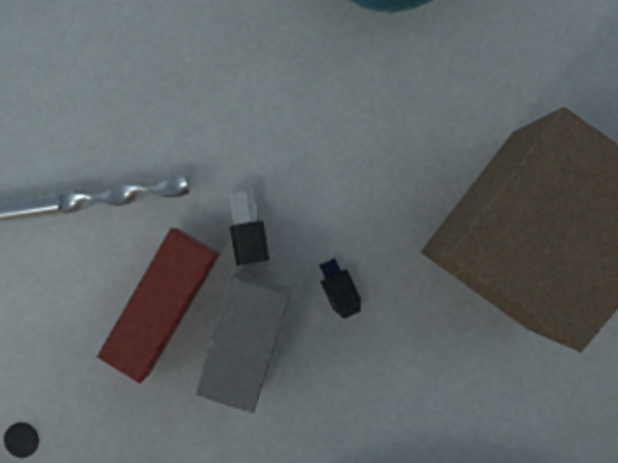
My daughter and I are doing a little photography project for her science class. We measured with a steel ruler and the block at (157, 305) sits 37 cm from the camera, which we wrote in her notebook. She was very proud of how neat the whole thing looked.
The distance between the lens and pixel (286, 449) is 40 cm.
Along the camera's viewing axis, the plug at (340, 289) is 39 cm out.
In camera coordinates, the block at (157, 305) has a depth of 37 cm.
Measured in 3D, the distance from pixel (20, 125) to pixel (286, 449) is 25 cm.
